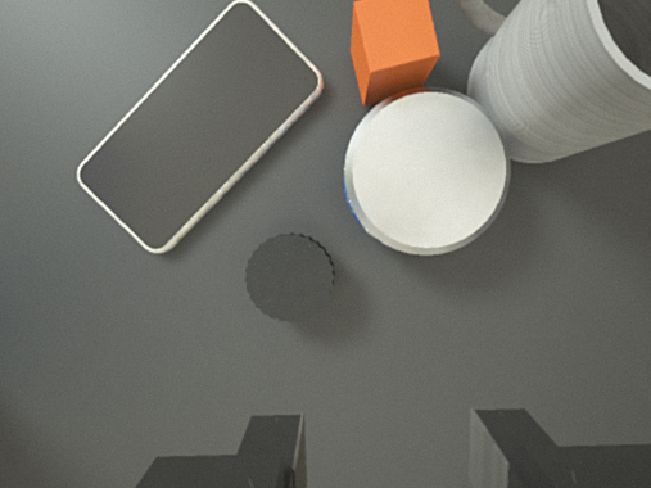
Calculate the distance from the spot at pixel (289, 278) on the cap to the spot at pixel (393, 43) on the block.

125 mm.

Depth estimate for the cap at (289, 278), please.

216 mm.

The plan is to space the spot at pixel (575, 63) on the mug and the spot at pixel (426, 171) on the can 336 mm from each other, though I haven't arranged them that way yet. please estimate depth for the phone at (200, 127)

230 mm.

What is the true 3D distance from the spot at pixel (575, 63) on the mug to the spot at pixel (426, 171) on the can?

77 mm.

